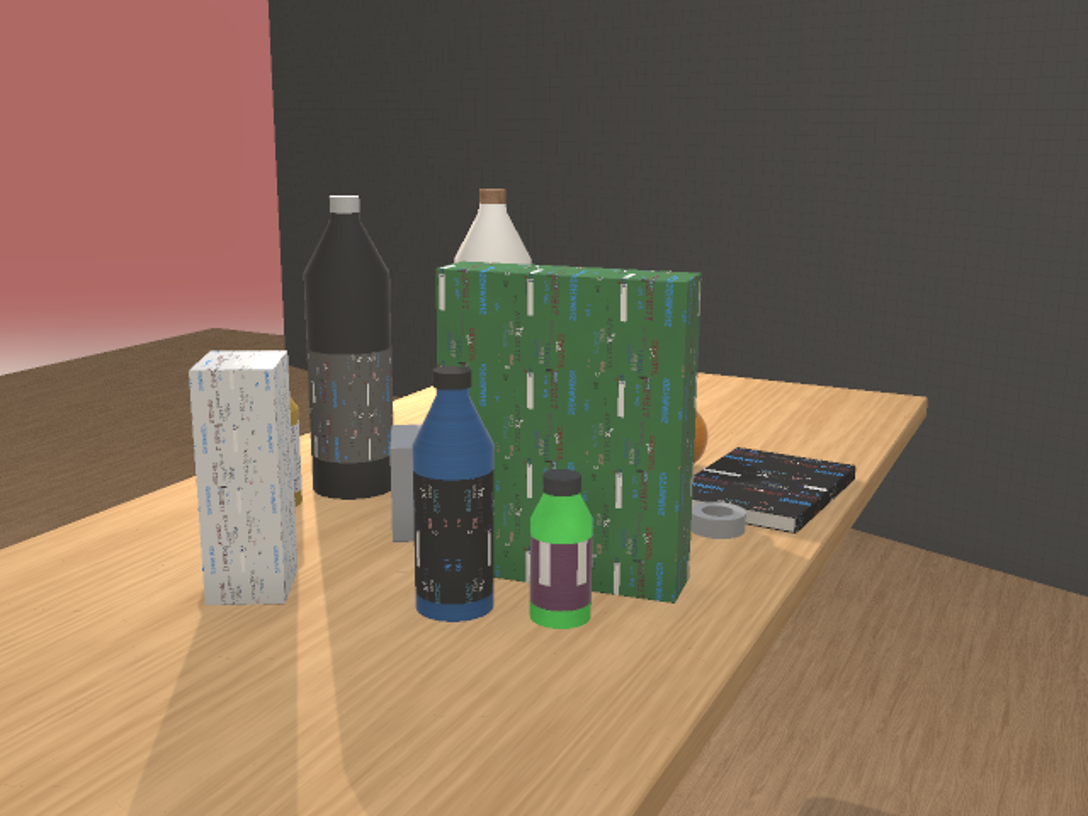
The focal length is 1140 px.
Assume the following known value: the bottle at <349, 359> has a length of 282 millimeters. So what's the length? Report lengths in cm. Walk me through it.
Actual span ≈ 28.2 cm (from the question)
So the length is 28.2 cm.
